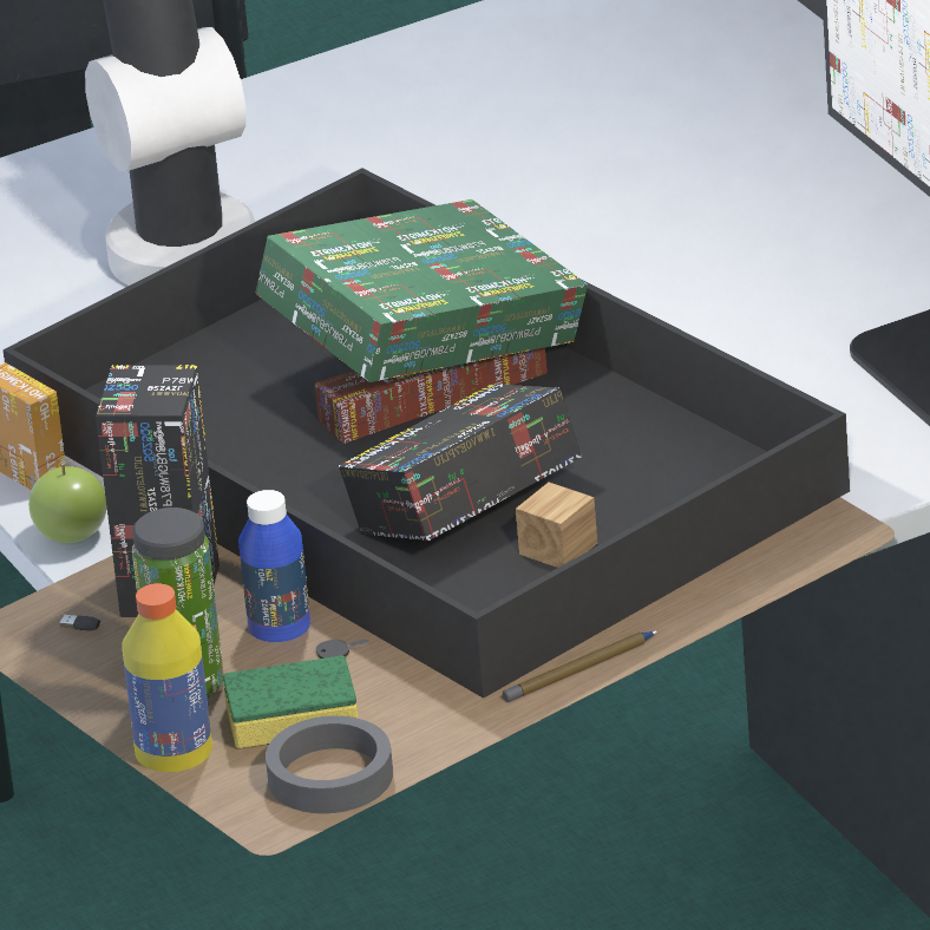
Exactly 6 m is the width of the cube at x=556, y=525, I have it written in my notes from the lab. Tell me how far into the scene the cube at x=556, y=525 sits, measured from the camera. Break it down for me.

6 m can't be right, so I'll go by the picture.
Physical span ~ 6.4 cm
Edge pixels: (517, 527), (595, 521)
Span in pixels = sqrt((595 - 517)**2 + (527 - 521)**2) = 78 px
Focal length ~ 6720 px
Depth = focal length * physical span / span in pixels = 6720 * 6.4 / 78 = 551.4 cm
